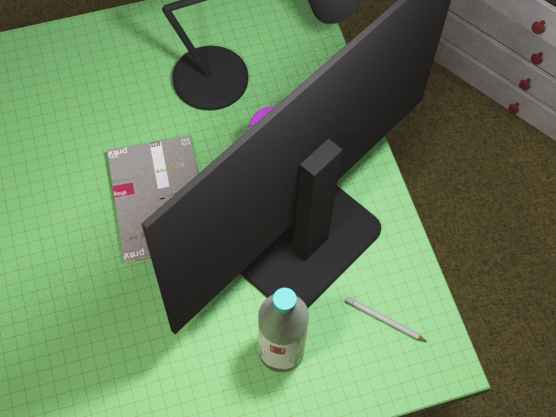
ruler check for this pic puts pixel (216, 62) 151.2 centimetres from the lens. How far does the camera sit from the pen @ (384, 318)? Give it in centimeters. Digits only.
130.8

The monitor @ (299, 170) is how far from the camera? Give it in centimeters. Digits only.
113.4

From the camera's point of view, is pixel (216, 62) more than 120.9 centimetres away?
Yes

